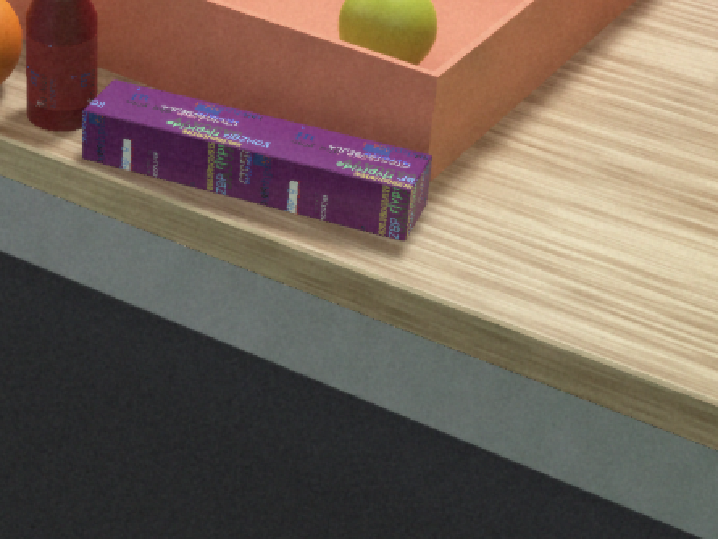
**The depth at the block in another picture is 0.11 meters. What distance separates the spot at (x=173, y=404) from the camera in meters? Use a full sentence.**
Along the camera's viewing axis, the spot at (x=173, y=404) is 1.893 meters out.

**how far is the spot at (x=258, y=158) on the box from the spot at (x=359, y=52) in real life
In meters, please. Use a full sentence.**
Measured point to point, the spot at (x=258, y=158) on the box and the spot at (x=359, y=52) are 0.091 meters apart.

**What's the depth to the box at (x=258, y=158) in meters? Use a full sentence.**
The range from the camera to the box at (x=258, y=158) is 0.981 meters.

